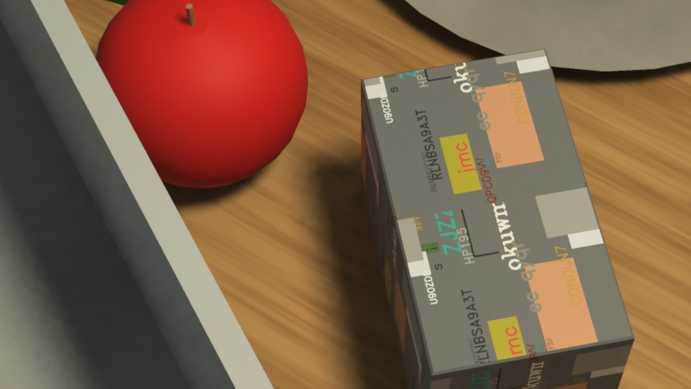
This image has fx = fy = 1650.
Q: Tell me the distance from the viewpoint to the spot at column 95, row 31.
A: 68.3 centimetres.
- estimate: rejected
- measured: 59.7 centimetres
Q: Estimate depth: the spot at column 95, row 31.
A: 59.7 centimetres.
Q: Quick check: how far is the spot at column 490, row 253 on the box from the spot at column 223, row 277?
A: 10.9 centimetres.
